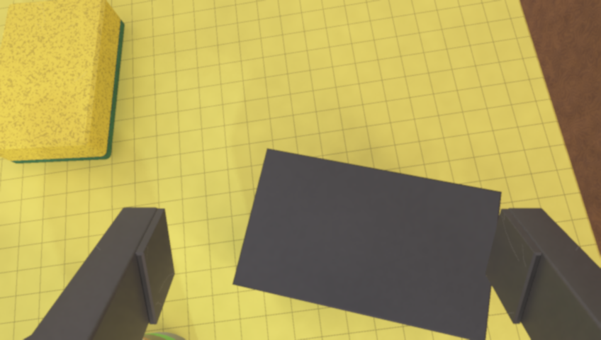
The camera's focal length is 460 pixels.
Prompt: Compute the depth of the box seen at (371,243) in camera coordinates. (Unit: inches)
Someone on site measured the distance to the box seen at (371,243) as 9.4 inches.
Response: 9.4 inches from the camera.

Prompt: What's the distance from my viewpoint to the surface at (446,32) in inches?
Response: It's 16.1 inches away.

